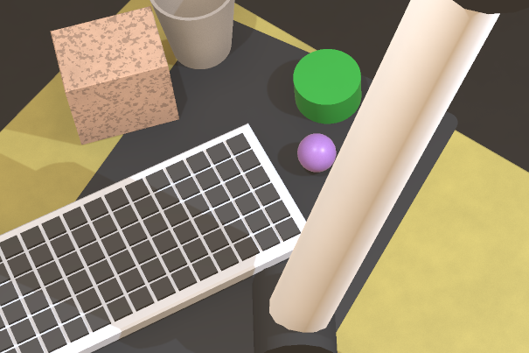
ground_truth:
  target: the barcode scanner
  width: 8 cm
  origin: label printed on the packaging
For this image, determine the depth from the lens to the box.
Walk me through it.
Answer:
Physical span ≈ 8.8 cm
Edge pixels: (64, 88), (166, 62)
Span in pixels = √((166 - 64)² + (88 - 62)²) = 105 px
Focal length ≈ 1520 px
Depth = focal length × physical span / span in pixels = 1520 × 8.8 / 105 = 127.4 cm
